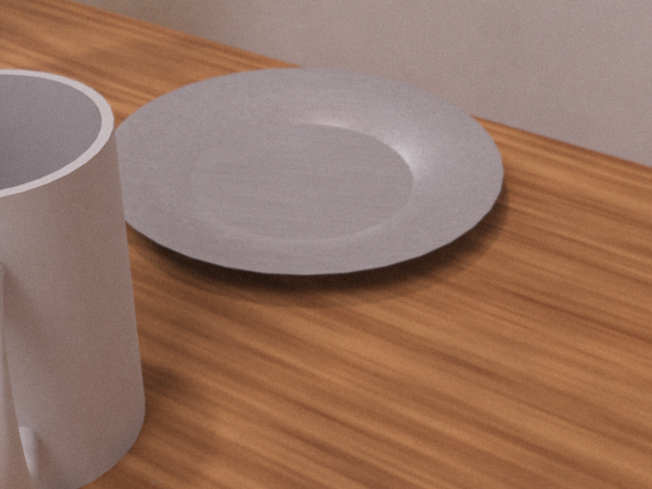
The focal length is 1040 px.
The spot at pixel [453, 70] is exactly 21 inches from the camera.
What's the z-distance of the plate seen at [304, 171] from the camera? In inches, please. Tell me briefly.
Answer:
15.4 inches.
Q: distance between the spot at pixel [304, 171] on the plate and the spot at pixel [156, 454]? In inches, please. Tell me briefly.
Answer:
5.7 inches
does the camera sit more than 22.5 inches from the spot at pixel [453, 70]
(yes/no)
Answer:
No.
